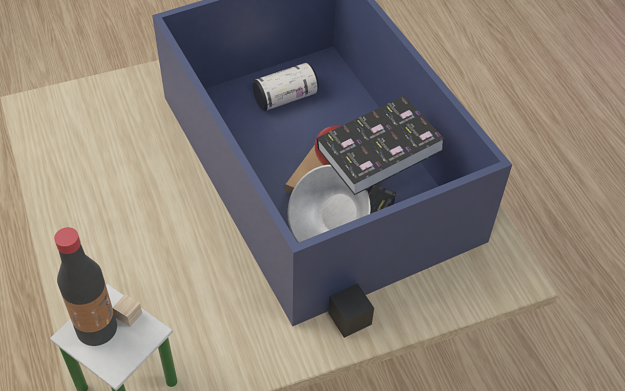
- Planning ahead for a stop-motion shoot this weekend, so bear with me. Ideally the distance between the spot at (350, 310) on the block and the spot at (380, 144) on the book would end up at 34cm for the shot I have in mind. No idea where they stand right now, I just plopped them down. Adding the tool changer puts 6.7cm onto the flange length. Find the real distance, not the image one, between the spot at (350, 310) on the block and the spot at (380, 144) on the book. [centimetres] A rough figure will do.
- The vector from the spot at (350, 310) on the block to the spot at (380, 144) on the book has a length of 29cm.
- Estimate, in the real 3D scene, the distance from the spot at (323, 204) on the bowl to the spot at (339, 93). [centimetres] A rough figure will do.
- Straight-line distance, the spot at (323, 204) on the bowl to the spot at (339, 93): 34cm.
